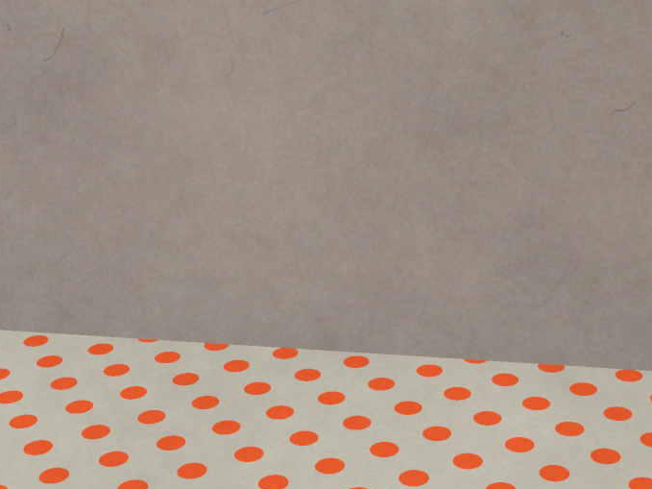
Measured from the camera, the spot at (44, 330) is 9 inches away.
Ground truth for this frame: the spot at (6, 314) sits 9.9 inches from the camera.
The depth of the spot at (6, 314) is 9.9 inches.
